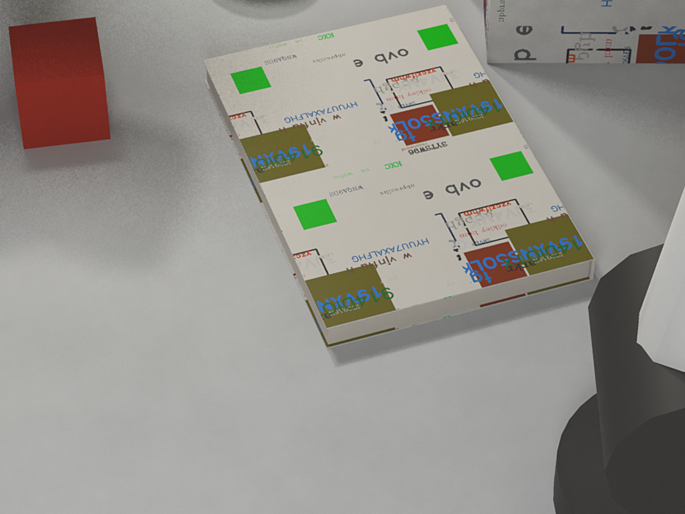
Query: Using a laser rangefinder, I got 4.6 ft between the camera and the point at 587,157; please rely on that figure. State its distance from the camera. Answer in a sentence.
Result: Along the camera's viewing axis, the point at 587,157 is 4.6 ft out.
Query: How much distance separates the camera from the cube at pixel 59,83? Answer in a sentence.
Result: The distance between the lens and the cube at pixel 59,83 is 4.5 ft.
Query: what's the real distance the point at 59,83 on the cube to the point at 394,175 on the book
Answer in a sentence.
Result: The segment joining the point at 59,83 on the cube and the point at 394,175 on the book has a length of 0.7 ft.
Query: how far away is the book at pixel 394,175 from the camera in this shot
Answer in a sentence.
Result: Measured from the camera, the book at pixel 394,175 is 4.5 ft away.
